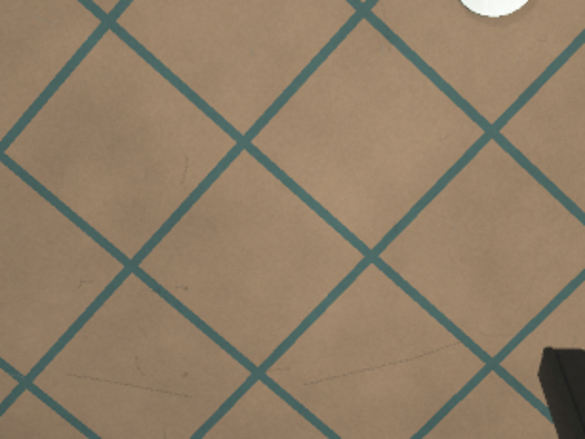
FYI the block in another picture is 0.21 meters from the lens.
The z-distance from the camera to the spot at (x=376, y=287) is 0.199 meters.
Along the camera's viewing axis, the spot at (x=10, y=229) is 0.2 meters out.
